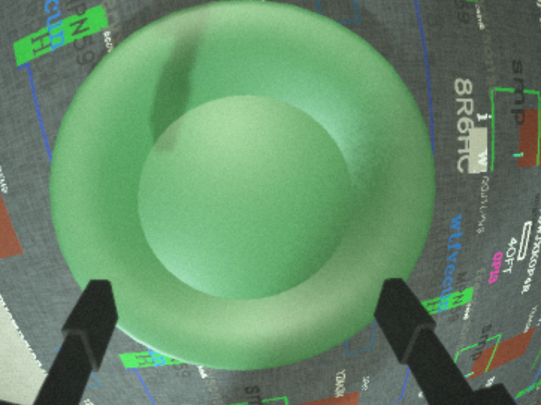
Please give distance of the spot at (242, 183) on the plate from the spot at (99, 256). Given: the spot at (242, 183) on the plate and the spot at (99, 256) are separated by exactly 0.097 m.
0.097 m

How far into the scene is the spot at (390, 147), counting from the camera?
0.178 m

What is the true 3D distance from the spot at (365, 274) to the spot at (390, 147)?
0.082 m

